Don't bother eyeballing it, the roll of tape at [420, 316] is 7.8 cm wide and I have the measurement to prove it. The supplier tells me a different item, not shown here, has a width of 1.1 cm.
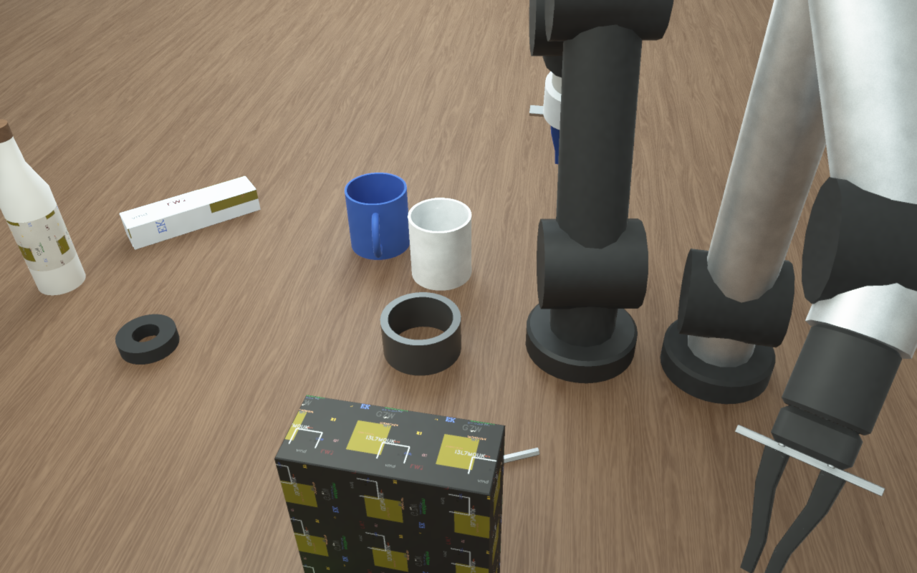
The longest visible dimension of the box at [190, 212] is 16.6 cm.
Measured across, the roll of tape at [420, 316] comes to 7.8 cm.
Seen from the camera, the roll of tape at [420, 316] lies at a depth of 80.1 cm.
